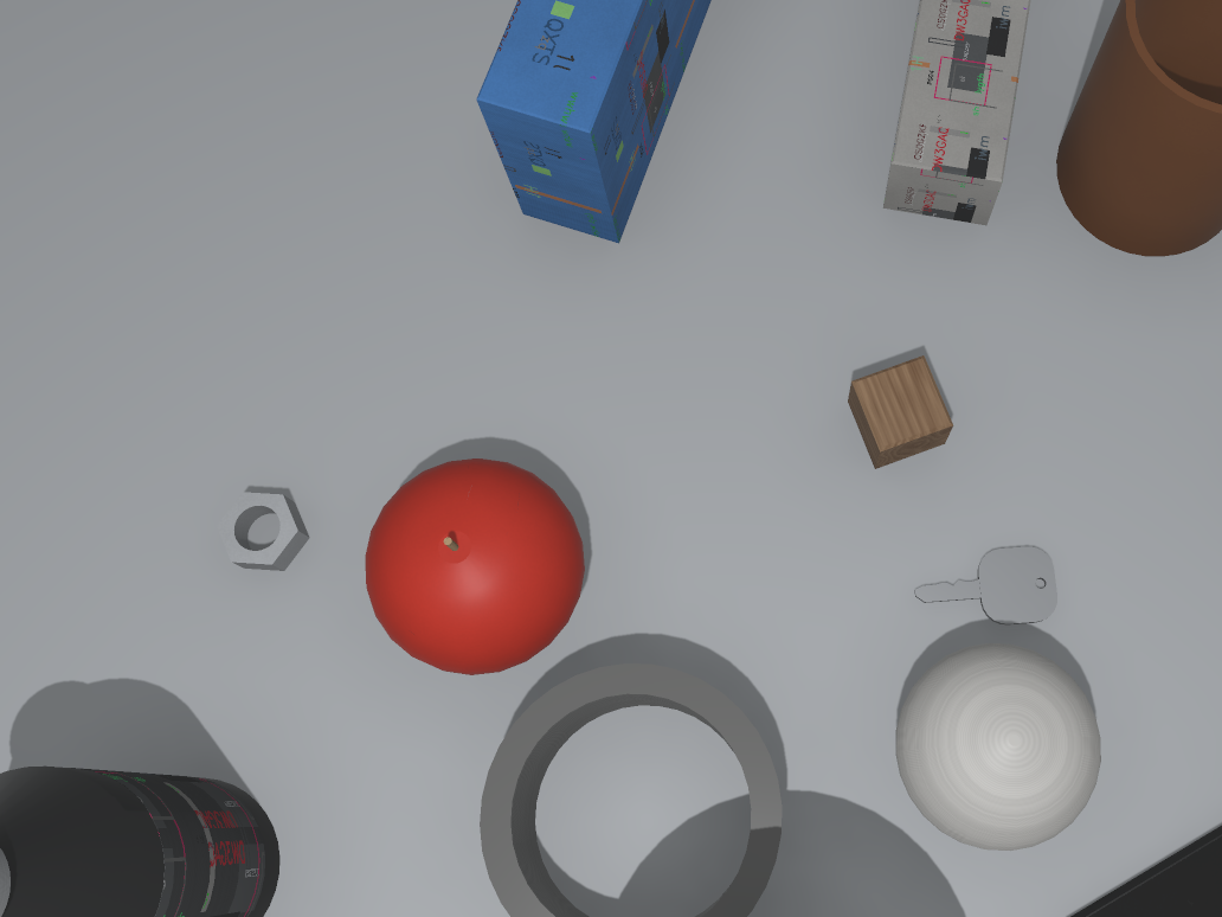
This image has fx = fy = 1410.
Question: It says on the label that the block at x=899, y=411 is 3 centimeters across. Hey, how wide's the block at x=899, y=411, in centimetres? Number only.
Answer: 3

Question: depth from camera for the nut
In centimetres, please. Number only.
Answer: 49.5

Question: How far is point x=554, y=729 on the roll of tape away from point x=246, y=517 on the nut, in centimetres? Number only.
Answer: 14.1

